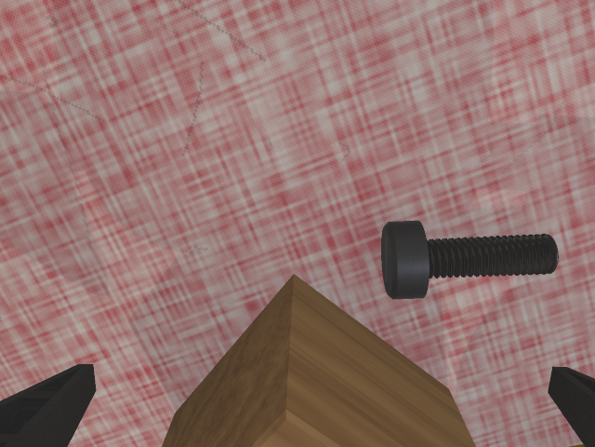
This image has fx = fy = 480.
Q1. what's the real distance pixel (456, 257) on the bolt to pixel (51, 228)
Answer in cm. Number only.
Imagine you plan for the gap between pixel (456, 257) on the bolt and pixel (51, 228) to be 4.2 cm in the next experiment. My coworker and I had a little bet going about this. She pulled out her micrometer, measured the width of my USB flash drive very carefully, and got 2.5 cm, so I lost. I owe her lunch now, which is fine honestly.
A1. 10.4

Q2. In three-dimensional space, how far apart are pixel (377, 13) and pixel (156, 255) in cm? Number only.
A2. 8.2

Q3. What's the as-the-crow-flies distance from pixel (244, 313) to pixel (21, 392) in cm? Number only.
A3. 5.5

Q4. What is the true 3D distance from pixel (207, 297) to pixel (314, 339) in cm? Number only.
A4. 4

